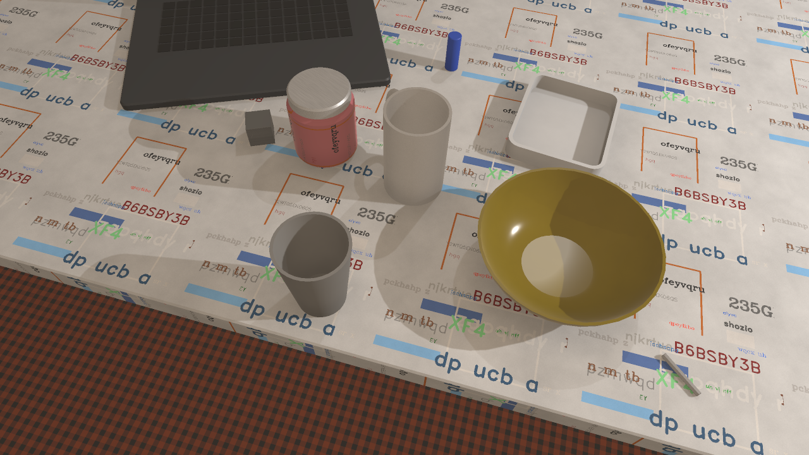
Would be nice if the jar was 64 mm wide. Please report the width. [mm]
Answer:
71 mm
